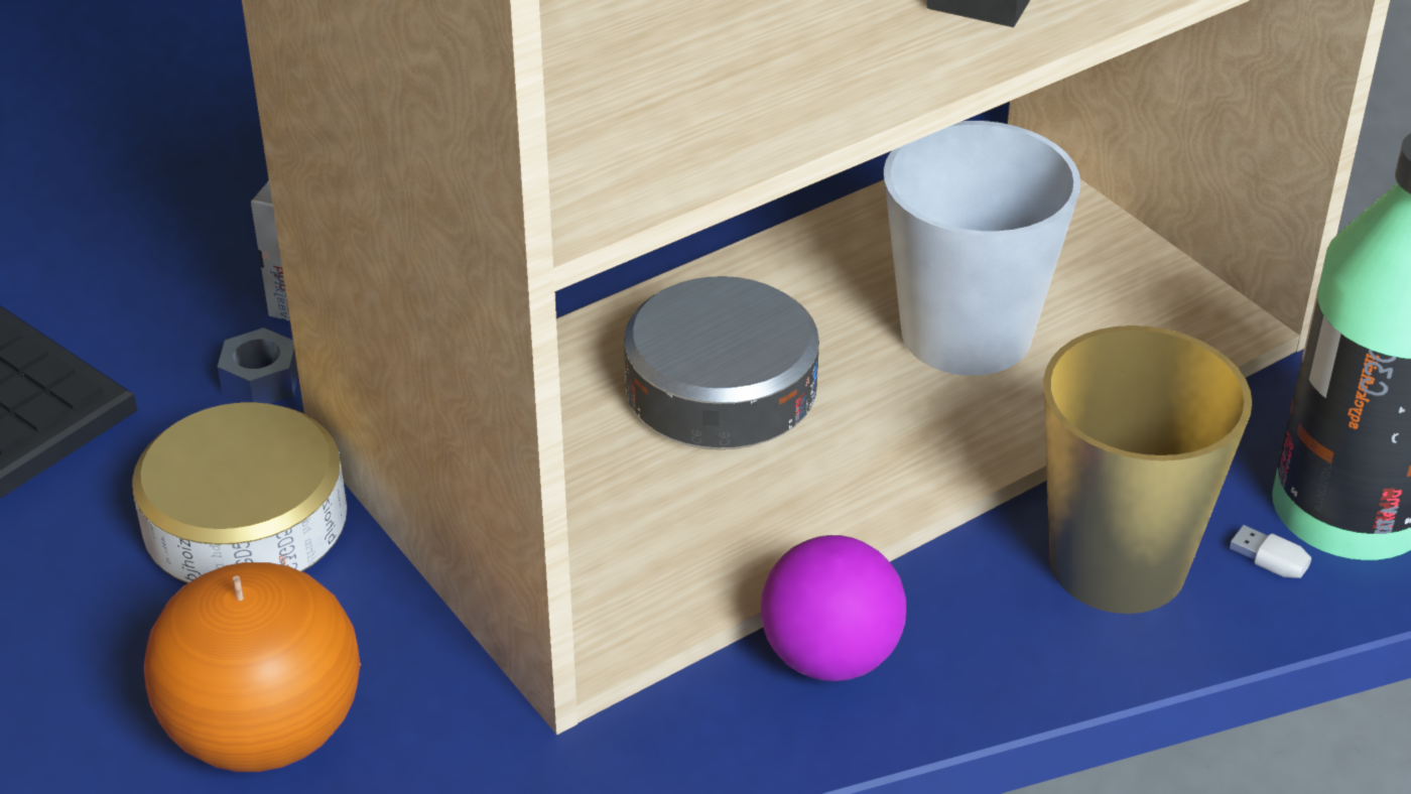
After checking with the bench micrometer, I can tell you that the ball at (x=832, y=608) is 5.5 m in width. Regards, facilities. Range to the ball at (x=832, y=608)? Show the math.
5.5 m can't be right, so I'll go by the picture.
Physical span ≈ 5.5 cm
Edges: (761, 608), (905, 608)
Apparent span = 905 - 761 = 144 px
Focal length ≈ 2300 px
Distance from the camera = focal length × physical span / apparent span = 2300 × 5.5 / 144 = 87.8 cm
